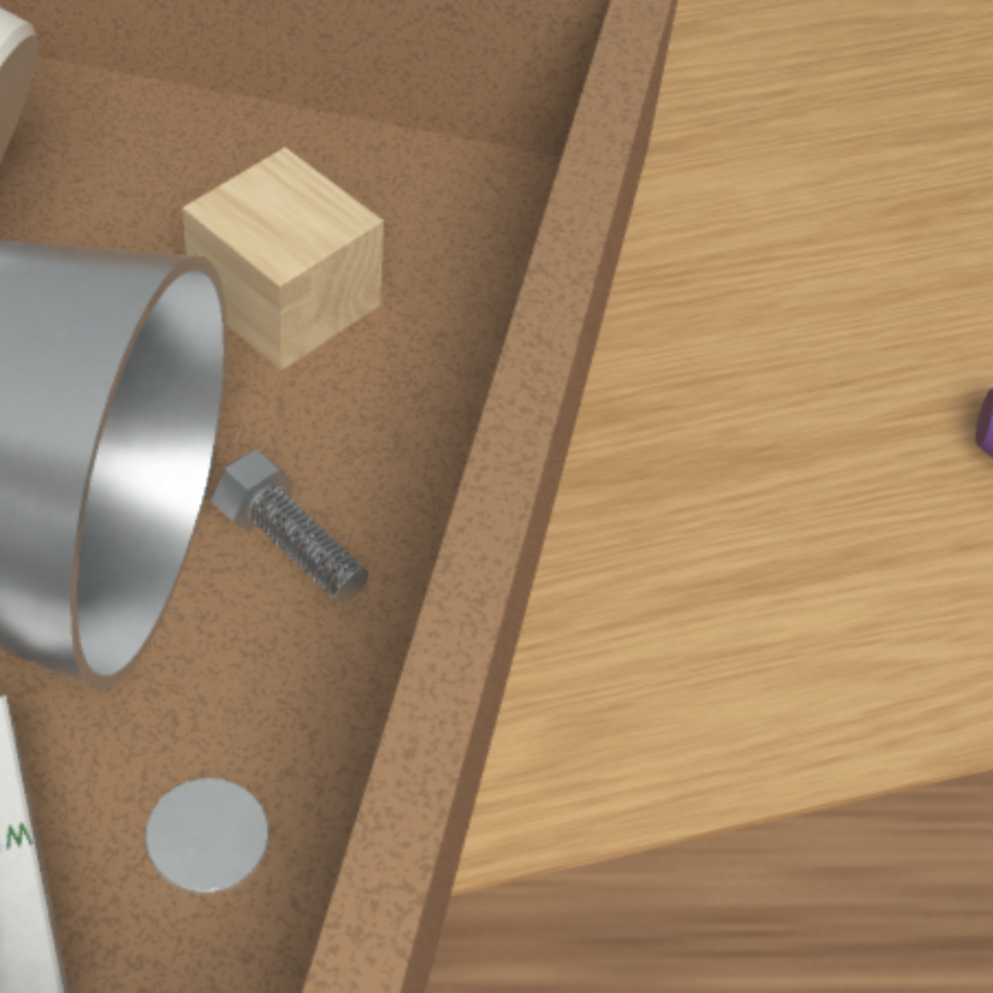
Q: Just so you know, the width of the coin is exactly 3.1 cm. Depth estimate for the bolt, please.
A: 46.8 cm
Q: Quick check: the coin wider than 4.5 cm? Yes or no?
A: No
